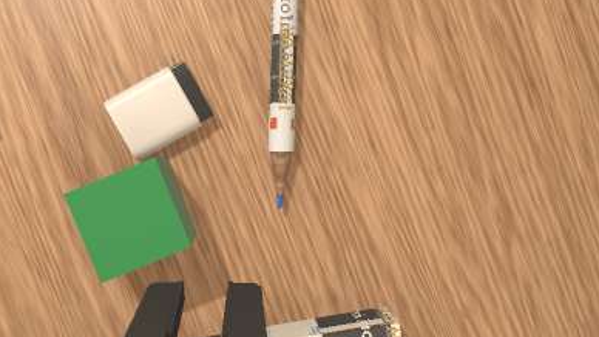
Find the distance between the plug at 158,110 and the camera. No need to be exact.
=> The camera is 0.26 m from the plug at 158,110.
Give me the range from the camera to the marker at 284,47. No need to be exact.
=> That's 0.26 m.
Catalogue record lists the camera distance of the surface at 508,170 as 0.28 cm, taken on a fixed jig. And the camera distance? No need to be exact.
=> I think there's been a mix-up: it looks like 0.28 m, not 0.28 cm.
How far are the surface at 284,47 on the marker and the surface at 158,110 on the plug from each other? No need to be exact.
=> Close to 0.06 m.
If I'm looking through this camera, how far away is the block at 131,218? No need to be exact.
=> Approximately 0.23 m.
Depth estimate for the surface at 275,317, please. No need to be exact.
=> The depth is 0.28 m.
